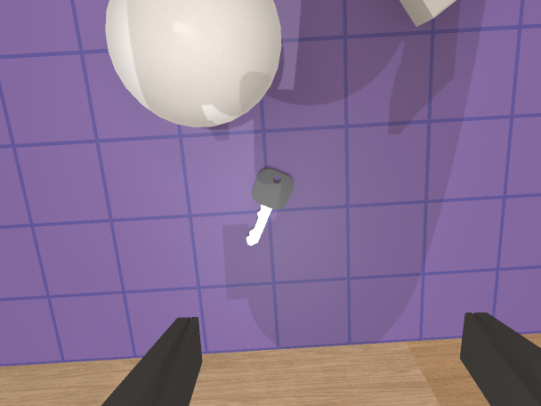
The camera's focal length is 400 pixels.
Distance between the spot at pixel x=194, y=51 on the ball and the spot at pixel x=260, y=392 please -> around 66.8 cm
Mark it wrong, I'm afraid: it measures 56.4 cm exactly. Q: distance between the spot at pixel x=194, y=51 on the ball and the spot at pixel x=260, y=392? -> 56.4 cm
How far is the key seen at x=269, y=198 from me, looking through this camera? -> around 17.4 cm
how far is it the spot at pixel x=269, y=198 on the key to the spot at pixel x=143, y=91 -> around 7.3 cm
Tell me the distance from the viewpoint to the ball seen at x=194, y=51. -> around 10.9 cm
